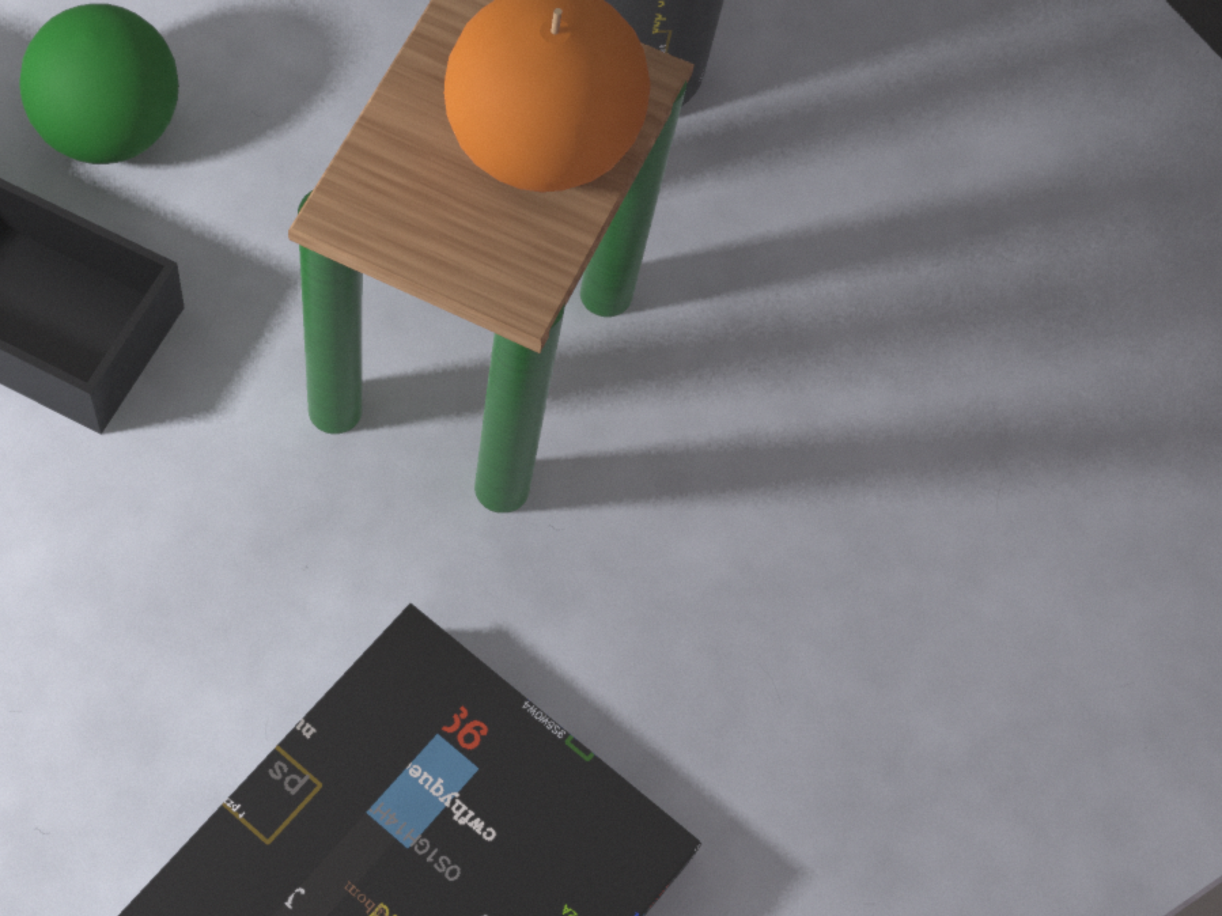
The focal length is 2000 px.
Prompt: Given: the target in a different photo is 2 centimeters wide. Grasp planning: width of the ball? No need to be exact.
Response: 6 centimeters

